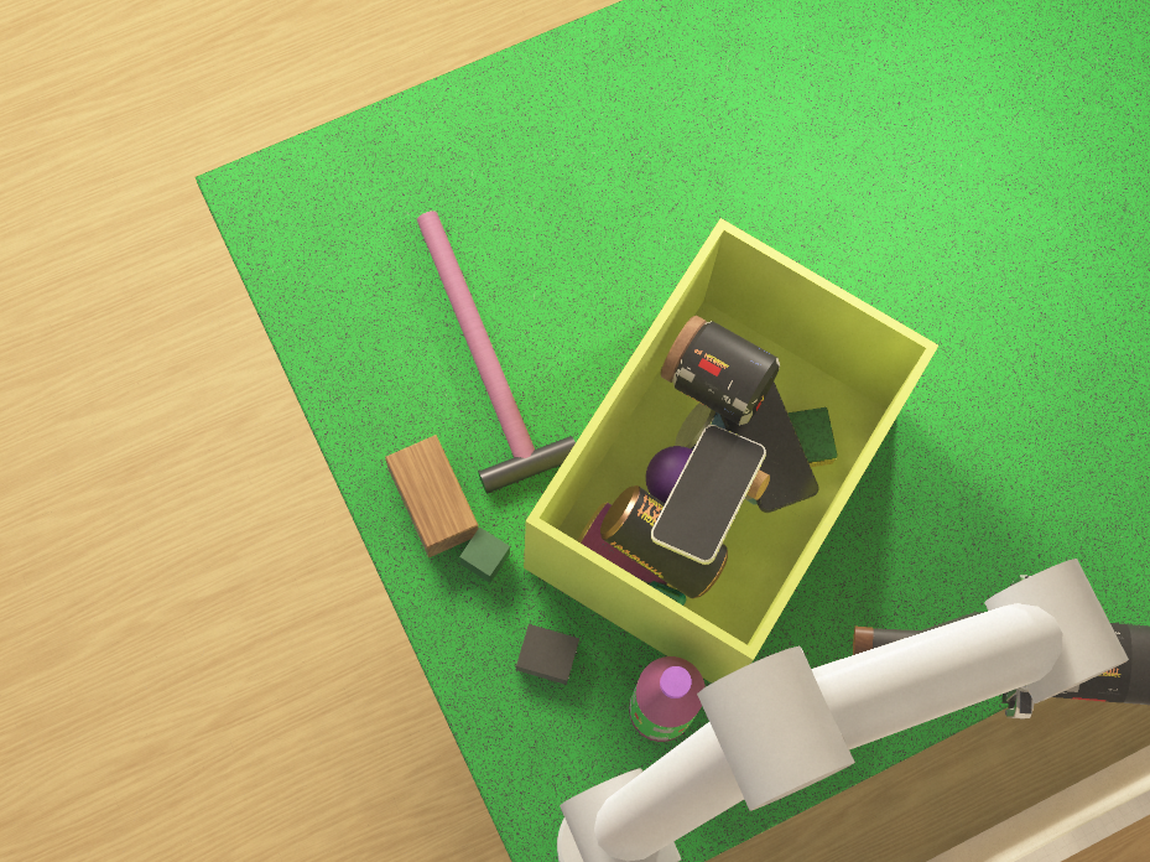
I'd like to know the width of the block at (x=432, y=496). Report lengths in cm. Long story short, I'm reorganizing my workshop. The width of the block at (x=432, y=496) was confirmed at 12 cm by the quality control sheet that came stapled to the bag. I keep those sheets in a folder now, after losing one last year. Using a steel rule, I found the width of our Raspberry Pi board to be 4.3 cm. 12 cm.
